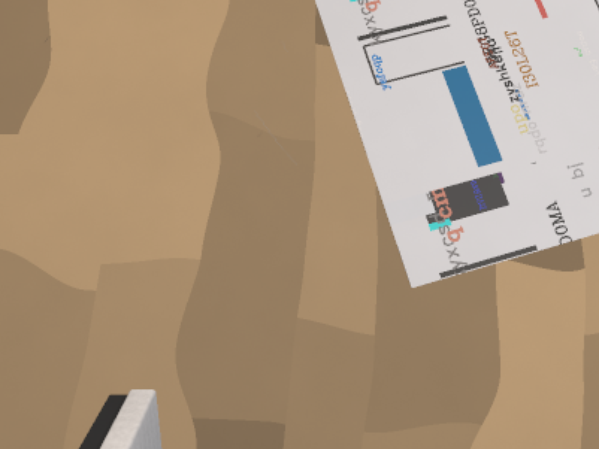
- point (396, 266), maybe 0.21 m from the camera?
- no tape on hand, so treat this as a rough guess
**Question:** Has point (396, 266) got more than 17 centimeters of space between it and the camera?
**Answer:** yes

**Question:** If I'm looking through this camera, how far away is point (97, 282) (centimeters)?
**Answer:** 23.2 centimeters

